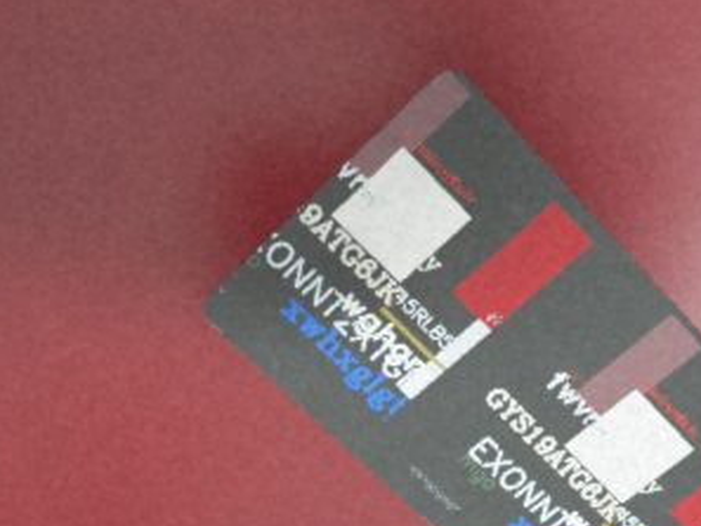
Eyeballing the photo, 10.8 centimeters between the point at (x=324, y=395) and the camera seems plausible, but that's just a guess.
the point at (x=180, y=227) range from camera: 14.5 centimeters
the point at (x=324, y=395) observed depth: 15 centimeters
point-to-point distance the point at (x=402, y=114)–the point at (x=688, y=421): 6.6 centimeters
